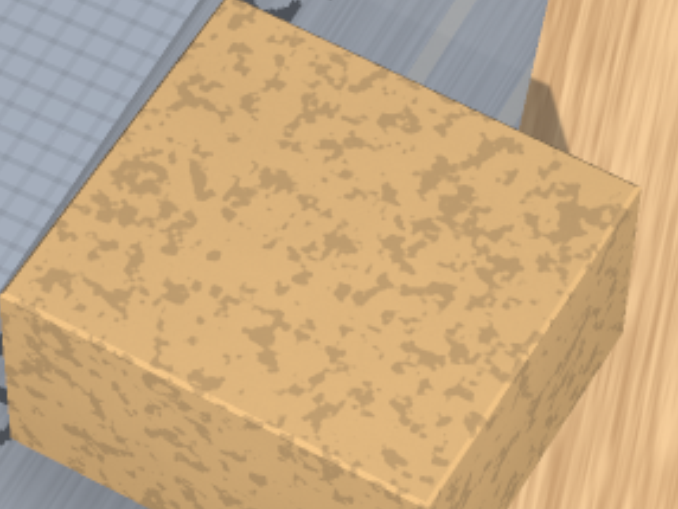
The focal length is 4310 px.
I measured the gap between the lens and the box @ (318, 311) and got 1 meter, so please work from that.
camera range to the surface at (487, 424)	0.987 meters
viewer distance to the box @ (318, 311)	1 meter
